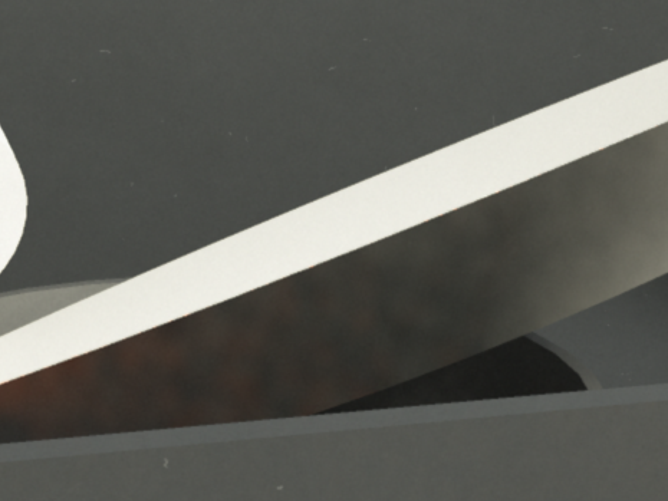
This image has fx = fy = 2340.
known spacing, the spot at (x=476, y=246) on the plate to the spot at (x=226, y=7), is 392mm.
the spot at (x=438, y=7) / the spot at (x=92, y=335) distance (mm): 242
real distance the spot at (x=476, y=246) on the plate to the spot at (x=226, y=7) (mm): 392
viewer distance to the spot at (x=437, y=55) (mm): 776
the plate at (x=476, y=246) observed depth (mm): 371
